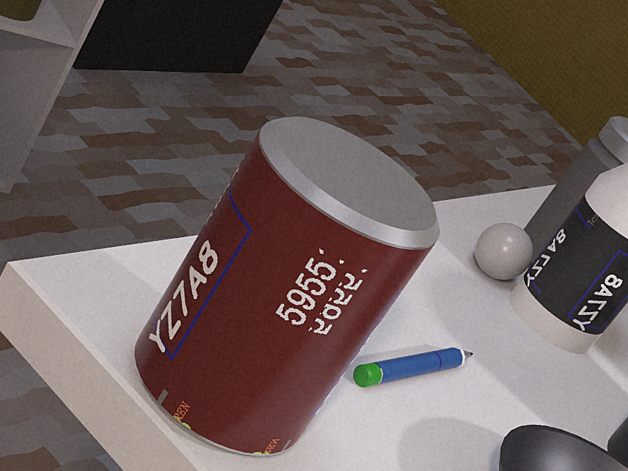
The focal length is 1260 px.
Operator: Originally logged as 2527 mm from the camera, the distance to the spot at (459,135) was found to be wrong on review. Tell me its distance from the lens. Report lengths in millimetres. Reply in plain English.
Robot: 3315 mm, roughly.
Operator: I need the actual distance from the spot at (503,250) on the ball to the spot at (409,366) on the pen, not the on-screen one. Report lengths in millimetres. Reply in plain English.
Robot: 164 mm
